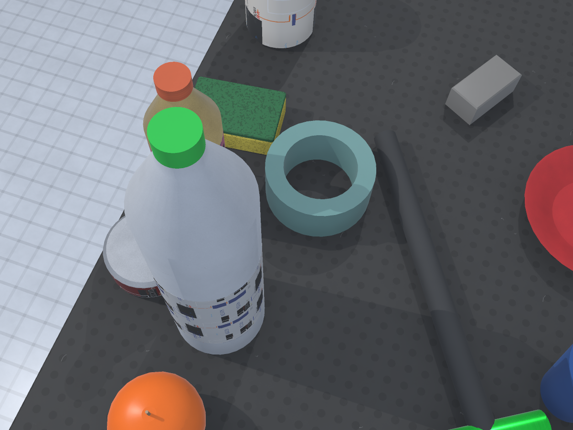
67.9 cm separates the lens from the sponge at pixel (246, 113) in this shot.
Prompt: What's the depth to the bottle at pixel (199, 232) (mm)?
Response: 375

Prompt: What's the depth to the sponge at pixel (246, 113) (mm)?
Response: 679

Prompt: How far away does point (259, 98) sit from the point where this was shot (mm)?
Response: 688

